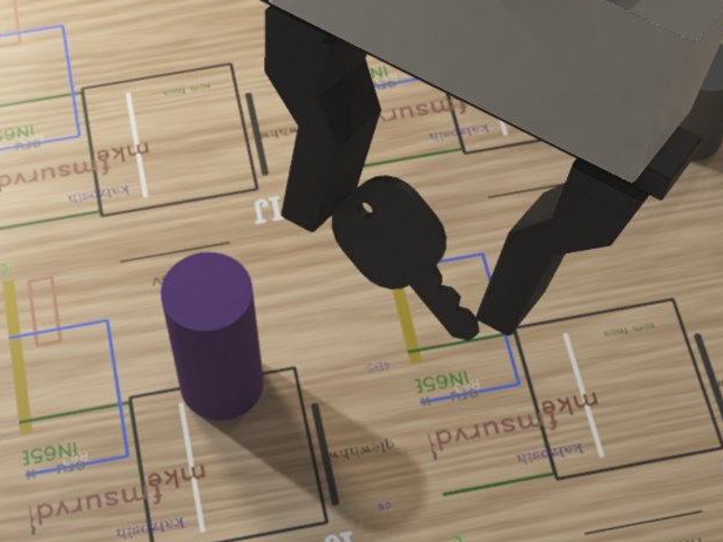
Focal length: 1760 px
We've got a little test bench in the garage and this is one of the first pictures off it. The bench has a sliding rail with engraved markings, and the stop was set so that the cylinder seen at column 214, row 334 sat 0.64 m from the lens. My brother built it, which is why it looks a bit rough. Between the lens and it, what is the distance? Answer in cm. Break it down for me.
Depth ~ 64.0 cm (given)
So the depth is 64.0 cm.
